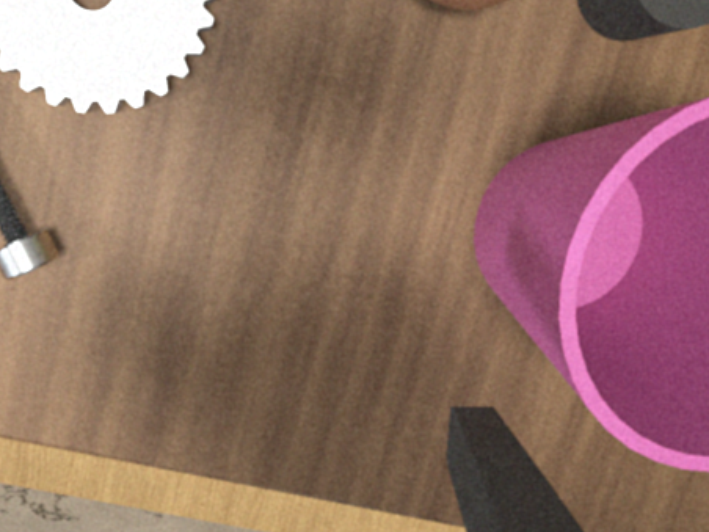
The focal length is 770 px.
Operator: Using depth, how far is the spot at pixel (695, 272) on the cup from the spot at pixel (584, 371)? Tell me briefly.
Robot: 77 millimetres or so.
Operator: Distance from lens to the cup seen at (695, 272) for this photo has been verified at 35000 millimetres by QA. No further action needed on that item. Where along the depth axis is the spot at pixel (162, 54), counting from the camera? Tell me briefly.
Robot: 189 millimetres, roughly.
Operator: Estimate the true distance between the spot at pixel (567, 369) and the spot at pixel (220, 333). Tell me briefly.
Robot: approx 103 millimetres
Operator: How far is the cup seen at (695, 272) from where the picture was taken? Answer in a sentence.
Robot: About 205 millimetres, going by the photo. Is 35000 millimetres a typo?
